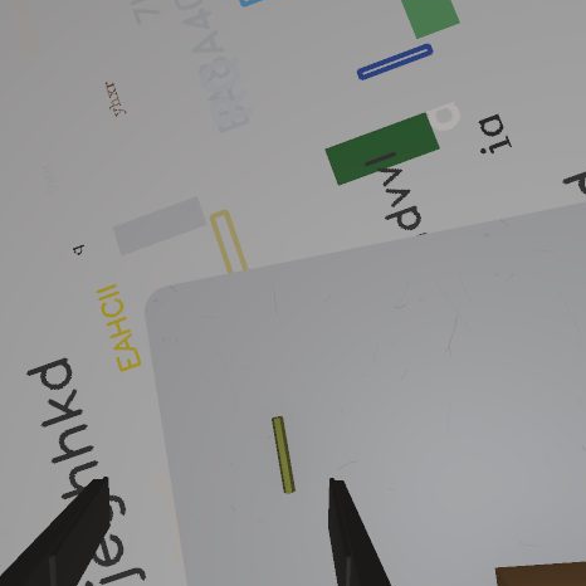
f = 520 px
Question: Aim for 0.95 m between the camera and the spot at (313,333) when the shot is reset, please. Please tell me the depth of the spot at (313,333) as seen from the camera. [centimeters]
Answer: 25.4

